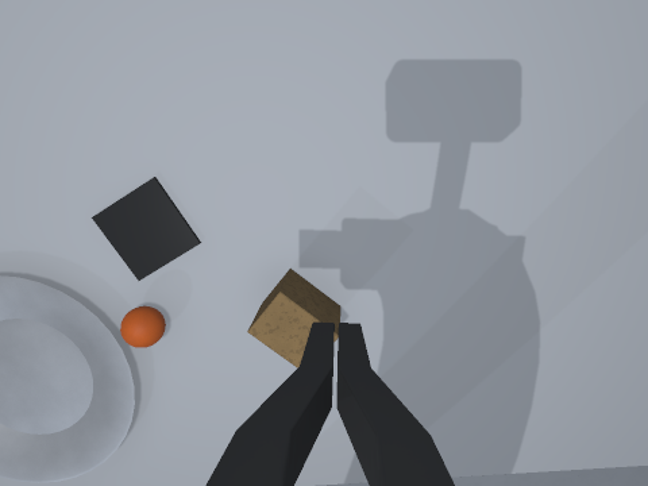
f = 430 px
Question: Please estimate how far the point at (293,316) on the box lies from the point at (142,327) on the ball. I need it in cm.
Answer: 15

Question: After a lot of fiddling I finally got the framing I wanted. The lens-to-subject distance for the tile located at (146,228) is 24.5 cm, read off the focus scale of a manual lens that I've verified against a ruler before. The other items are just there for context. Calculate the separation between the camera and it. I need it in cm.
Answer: 24.5

